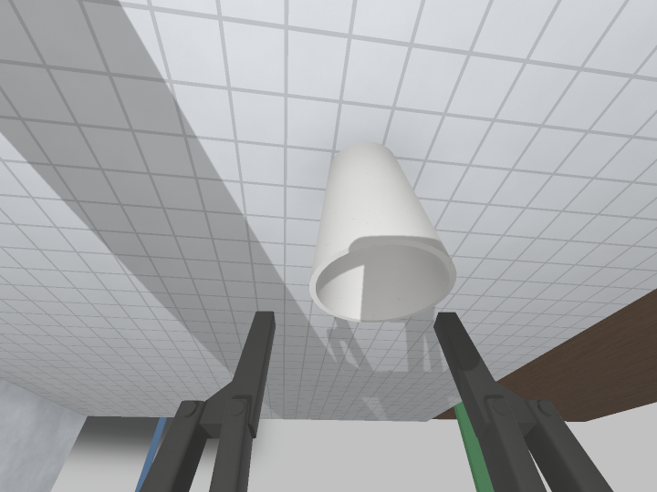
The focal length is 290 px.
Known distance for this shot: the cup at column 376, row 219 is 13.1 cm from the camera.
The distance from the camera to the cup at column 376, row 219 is 13.1 cm.
